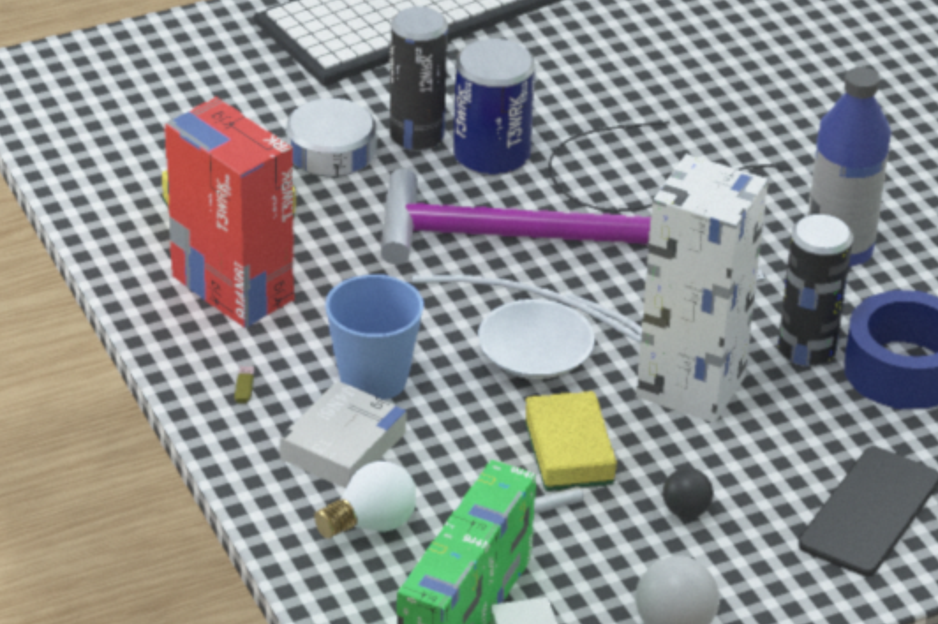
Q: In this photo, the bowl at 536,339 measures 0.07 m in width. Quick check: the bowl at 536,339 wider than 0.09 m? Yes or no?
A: no
